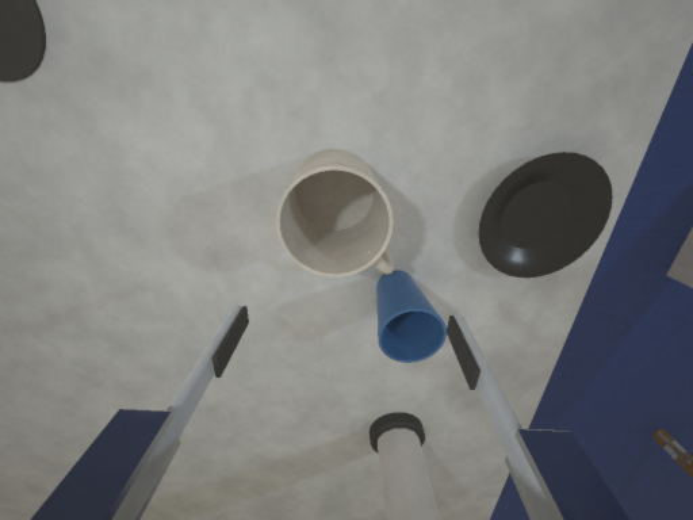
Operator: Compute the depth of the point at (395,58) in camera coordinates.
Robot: 276mm
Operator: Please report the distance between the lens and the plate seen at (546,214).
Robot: 344mm
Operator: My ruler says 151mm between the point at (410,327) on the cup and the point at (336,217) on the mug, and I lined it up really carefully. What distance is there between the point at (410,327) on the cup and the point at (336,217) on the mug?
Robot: 151mm
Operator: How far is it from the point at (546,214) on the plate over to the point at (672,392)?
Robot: 2177mm
